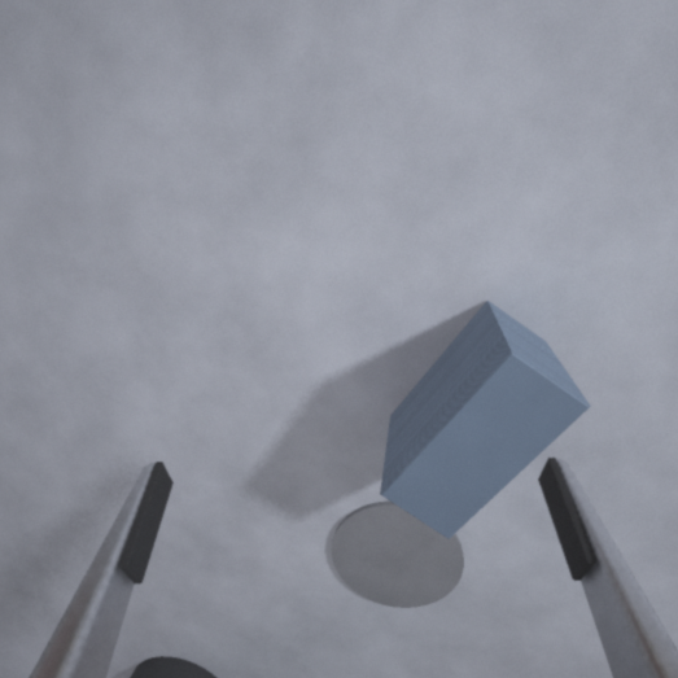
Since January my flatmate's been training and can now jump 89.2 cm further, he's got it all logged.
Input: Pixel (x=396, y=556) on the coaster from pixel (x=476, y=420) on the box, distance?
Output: 16 cm
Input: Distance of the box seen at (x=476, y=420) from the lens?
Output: 18 cm
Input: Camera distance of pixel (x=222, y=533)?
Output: 32.1 cm
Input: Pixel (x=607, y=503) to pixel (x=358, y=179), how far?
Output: 22.8 cm
